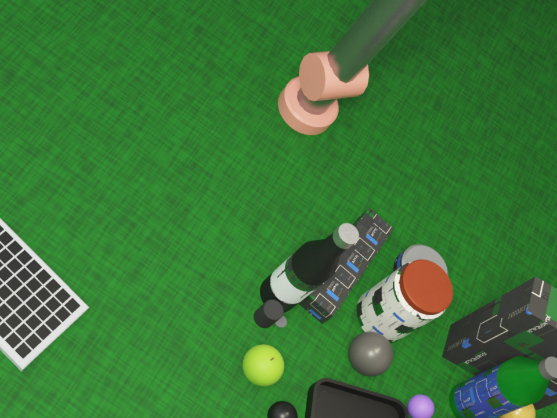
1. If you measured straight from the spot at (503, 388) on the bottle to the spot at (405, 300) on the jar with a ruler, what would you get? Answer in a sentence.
It comes to 0.6 feet.
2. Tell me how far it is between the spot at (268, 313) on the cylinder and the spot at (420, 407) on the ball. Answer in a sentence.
That's roughly 0.9 feet.
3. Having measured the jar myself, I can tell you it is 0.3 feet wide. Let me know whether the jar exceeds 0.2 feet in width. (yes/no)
Yes.
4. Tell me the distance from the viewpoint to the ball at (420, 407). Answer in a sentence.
That's 4.8 feet.
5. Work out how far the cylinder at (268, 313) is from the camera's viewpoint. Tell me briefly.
4.7 feet from the camera.
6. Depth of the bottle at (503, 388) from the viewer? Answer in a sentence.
The camera is 4.6 feet from the bottle at (503, 388).
